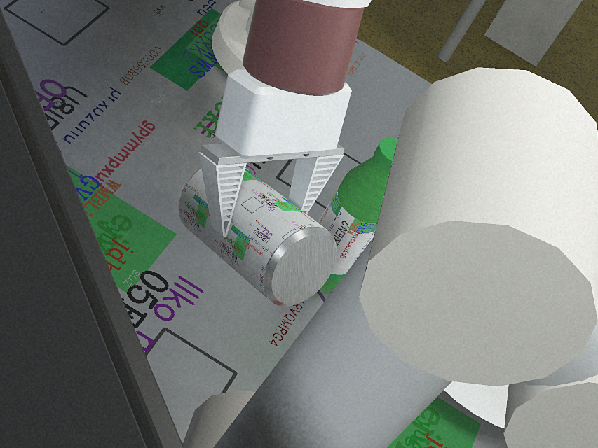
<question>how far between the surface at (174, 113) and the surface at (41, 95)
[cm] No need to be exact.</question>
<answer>13cm</answer>
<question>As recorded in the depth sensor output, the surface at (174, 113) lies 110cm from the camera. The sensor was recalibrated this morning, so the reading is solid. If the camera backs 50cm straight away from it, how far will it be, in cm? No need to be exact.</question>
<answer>160cm</answer>
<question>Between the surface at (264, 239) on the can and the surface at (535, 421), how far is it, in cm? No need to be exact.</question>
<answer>26cm</answer>
